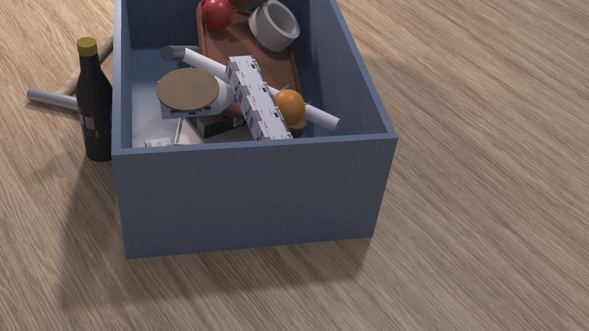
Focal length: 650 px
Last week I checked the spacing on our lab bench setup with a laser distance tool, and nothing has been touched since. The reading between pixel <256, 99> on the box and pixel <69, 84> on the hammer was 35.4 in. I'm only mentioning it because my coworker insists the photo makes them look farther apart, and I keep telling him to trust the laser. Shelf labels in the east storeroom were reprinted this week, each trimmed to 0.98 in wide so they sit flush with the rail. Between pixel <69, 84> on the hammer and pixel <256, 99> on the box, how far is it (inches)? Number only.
35.4

